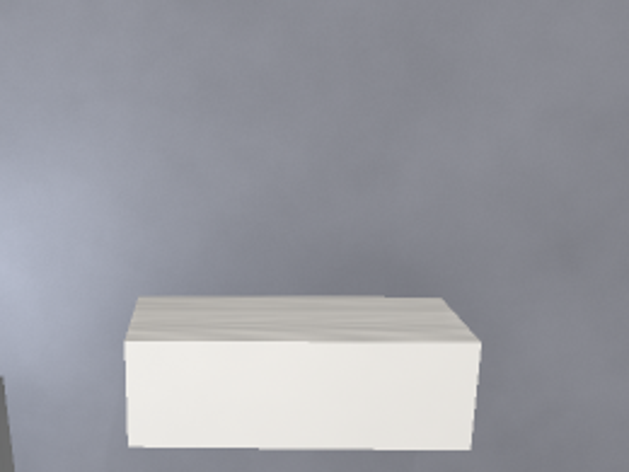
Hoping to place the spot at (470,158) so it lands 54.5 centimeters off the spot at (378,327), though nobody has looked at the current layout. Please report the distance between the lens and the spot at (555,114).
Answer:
28 centimeters
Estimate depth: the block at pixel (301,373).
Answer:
24.2 centimeters
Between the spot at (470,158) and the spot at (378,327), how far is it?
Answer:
6.9 centimeters
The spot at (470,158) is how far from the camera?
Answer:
27.9 centimeters
